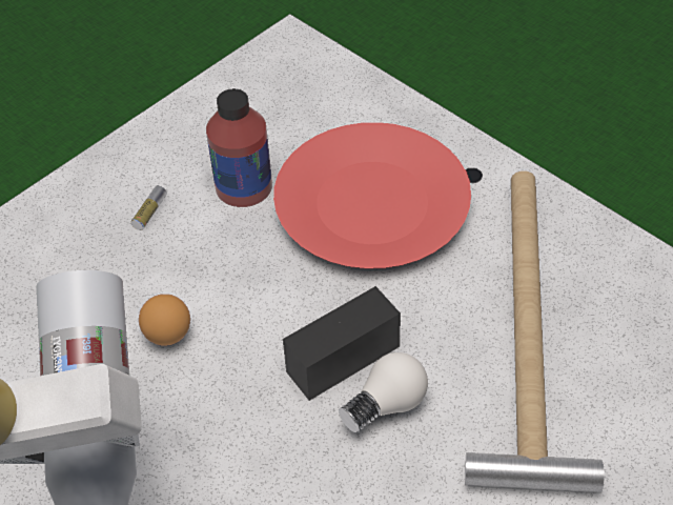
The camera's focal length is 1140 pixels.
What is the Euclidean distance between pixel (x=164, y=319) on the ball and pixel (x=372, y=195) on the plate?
26cm
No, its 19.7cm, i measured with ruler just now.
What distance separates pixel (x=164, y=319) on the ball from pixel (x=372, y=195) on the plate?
19.7cm
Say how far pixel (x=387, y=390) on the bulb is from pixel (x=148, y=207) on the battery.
24.9cm
